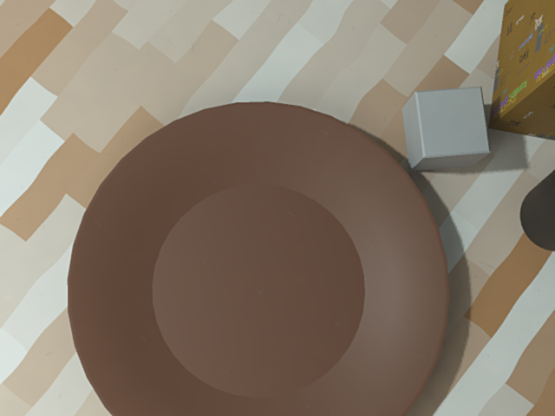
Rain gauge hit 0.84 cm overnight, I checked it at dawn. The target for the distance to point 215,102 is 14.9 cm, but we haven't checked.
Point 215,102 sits 63 cm from the camera.
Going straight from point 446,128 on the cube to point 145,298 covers 22.6 cm.
